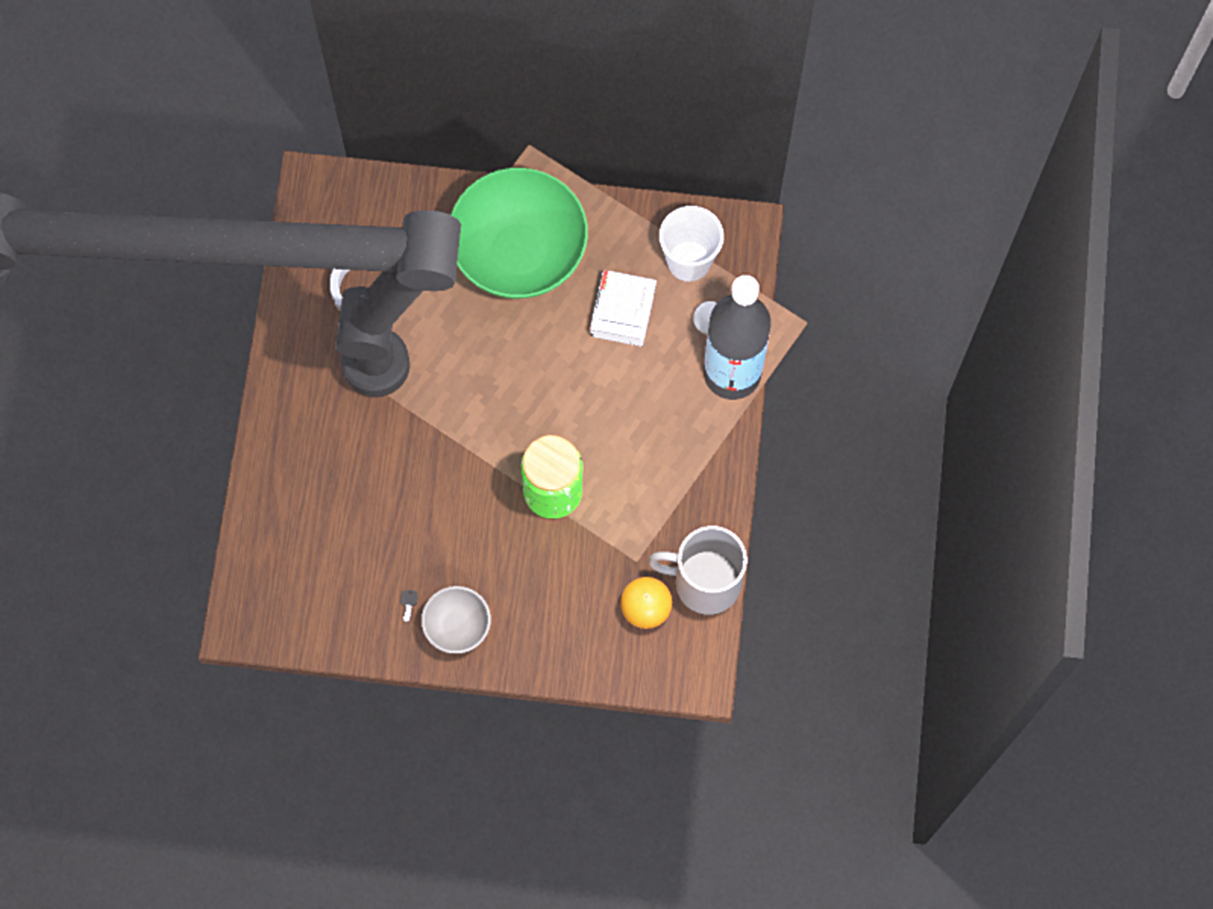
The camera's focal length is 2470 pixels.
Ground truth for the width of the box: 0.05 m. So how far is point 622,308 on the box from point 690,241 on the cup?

I get 0.1 m.

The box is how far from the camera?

The camera is 2.32 m from the box.

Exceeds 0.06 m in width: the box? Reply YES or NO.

NO

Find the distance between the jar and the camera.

The depth is 2.2 m.

